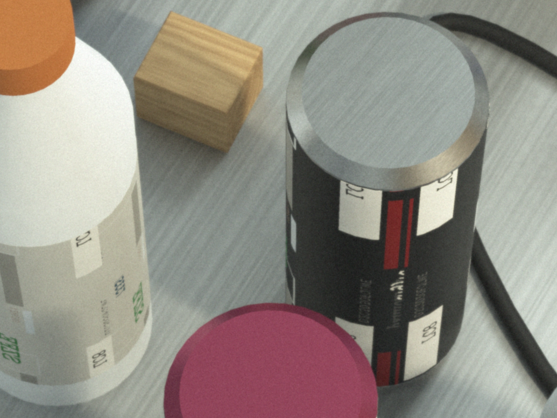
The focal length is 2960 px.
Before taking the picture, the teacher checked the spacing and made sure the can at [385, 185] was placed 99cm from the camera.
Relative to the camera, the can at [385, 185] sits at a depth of 99cm.
